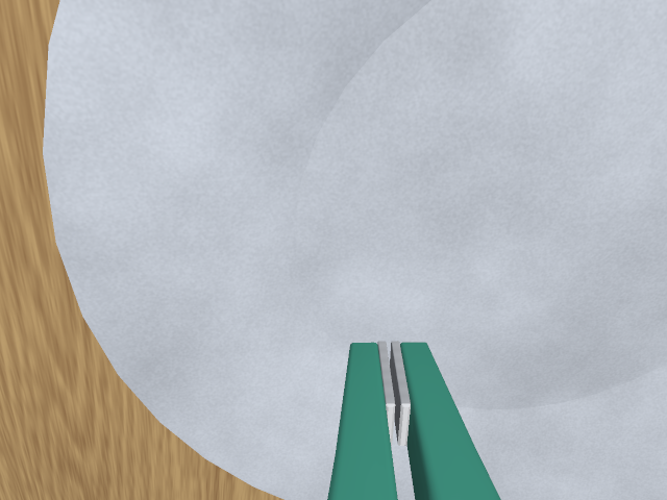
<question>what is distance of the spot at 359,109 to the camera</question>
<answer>3.9 inches</answer>
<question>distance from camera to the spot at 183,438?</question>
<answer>5.2 inches</answer>
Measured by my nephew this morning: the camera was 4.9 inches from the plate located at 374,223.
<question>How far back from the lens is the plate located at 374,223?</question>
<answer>4.9 inches</answer>
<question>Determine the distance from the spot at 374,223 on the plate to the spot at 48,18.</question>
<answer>3.3 inches</answer>
